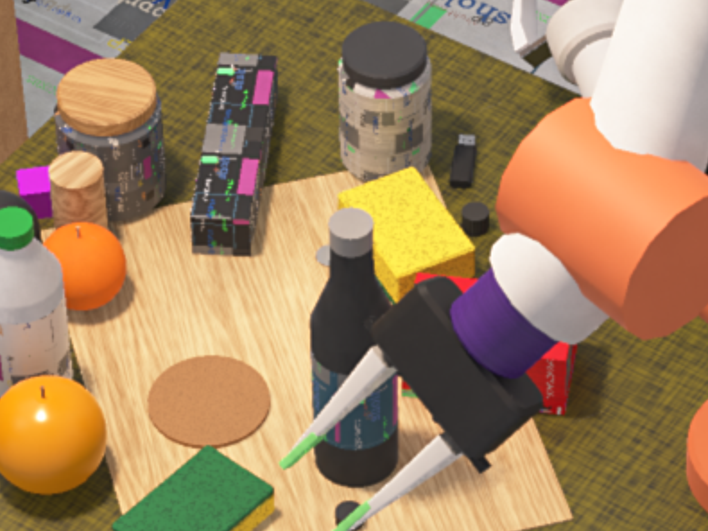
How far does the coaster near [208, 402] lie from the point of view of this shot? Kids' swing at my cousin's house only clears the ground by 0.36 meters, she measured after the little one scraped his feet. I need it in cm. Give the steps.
Physical size ≈ 8.7 cm
Endpoints: (147, 401), (269, 401)
Size in the image = 269 − 147 = 122 px
Focal length ≈ 3680 px
Distance = focal length × physical size ÷ size in the image = 3680 × 8.7 ÷ 122 = 262.4 cm
